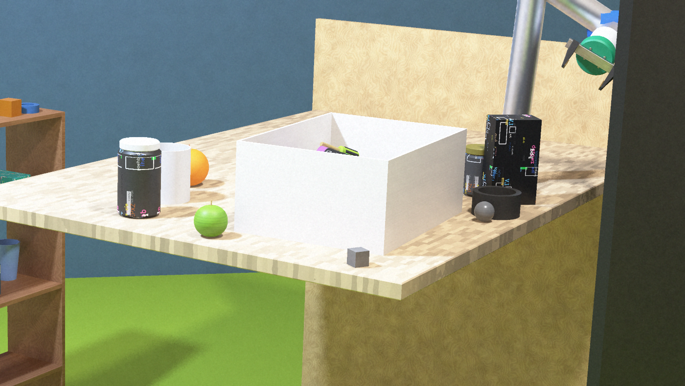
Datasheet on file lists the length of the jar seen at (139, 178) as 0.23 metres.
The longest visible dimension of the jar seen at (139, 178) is 0.23 metres.
